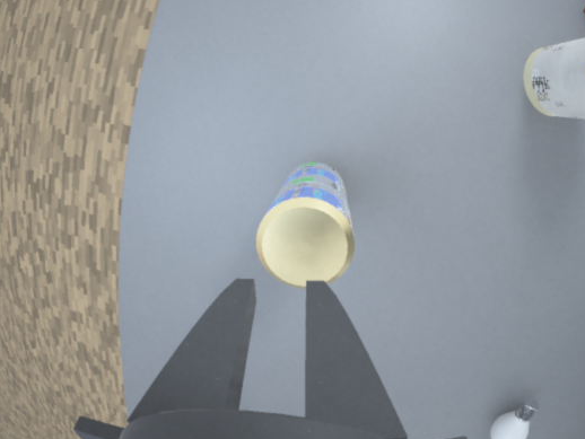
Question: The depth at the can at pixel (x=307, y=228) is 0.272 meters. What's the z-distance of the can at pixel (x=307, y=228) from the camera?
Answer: The camera is 0.272 meters from the can at pixel (x=307, y=228).

